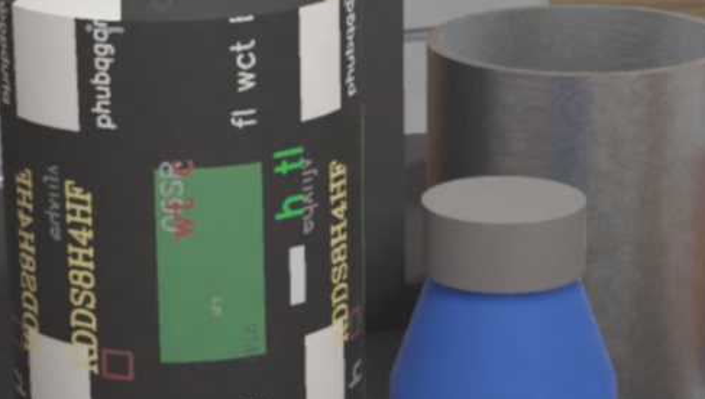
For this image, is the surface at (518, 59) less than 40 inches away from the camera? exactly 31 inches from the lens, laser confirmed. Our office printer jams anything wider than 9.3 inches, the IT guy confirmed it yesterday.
yes

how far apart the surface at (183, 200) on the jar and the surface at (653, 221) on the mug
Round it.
roughly 5 inches

